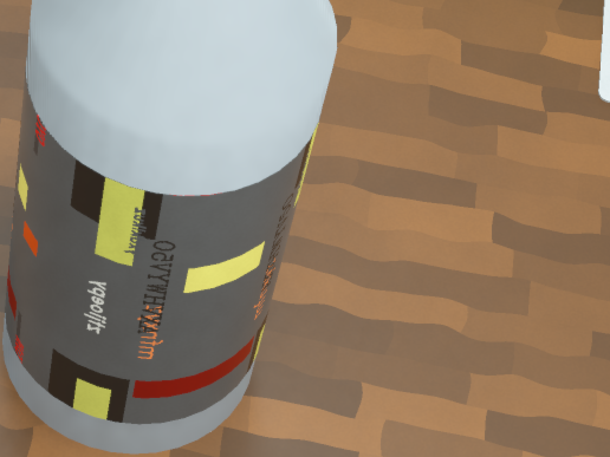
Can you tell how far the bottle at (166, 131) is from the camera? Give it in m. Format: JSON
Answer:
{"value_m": 0.444}
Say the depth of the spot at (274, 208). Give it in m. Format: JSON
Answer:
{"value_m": 0.482}
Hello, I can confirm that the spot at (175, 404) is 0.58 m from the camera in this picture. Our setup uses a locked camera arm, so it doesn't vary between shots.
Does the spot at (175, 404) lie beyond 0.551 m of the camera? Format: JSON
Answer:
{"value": true}
